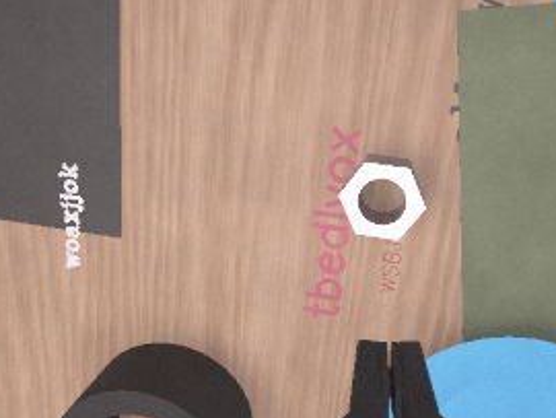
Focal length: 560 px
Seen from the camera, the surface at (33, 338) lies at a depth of 15.2 in.
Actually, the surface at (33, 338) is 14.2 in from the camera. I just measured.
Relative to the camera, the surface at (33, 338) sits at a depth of 14.2 in.
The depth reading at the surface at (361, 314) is 12.1 in.
